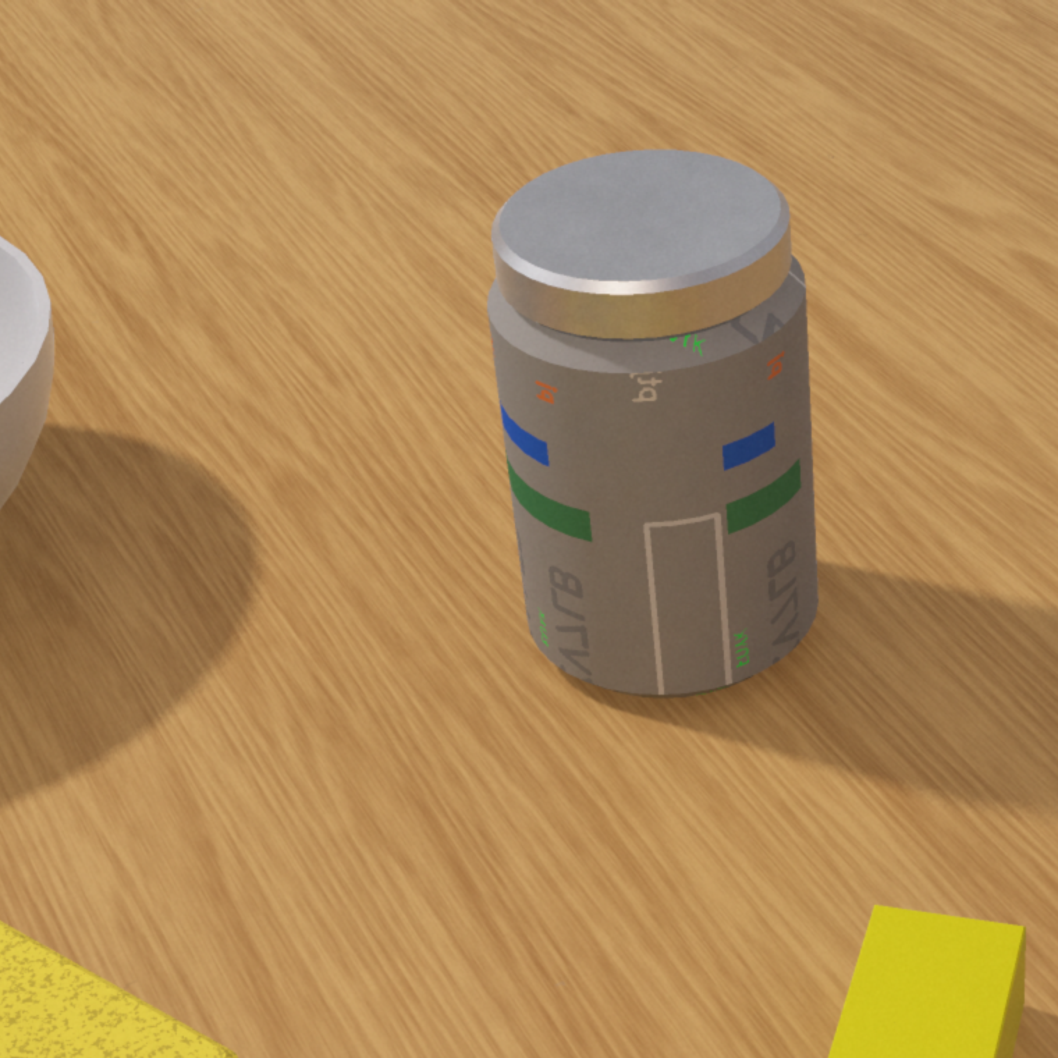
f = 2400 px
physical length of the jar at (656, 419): 5.1 inches
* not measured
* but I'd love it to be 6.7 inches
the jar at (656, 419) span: 5.1 inches
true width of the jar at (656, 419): 2.8 inches
